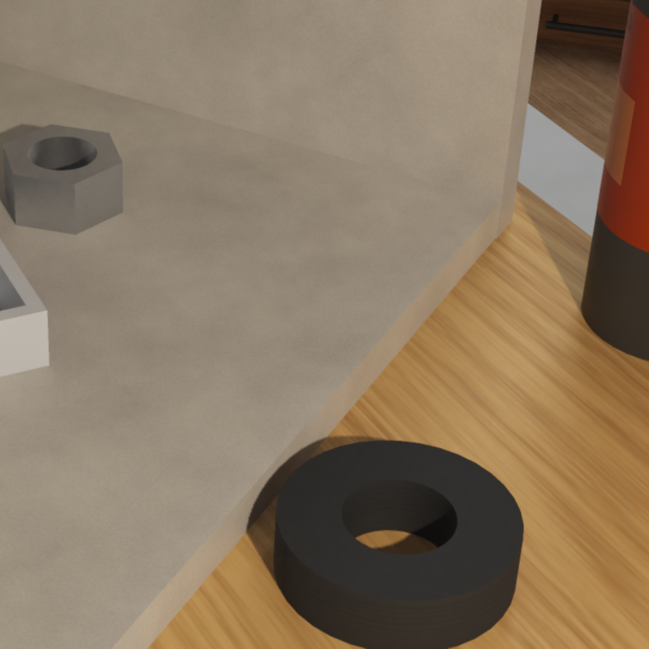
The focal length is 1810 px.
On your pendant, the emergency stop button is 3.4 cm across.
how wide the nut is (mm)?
41 millimeters
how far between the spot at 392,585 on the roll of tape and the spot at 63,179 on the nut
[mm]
209 millimeters
